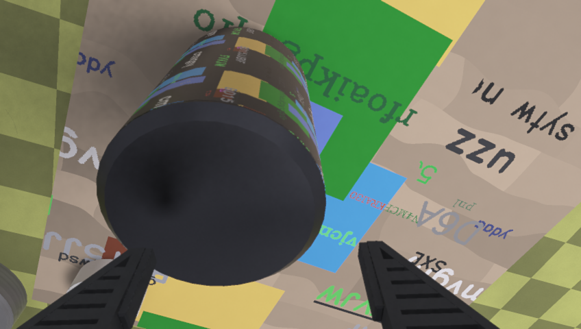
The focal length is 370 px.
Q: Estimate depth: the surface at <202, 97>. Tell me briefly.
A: The surface at <202, 97> is at a depth of 10.6 centimeters.
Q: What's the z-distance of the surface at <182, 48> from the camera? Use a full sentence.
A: The z-distance from the camera to the surface at <182, 48> is 20 centimeters.
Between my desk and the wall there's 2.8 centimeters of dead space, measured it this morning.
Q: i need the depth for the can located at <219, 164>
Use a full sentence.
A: The distance between the lens and the can located at <219, 164> is 11 centimeters.
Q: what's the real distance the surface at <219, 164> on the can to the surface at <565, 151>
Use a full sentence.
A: Measured in 3D, the distance from the surface at <219, 164> on the can to the surface at <565, 151> is 23.4 centimeters.
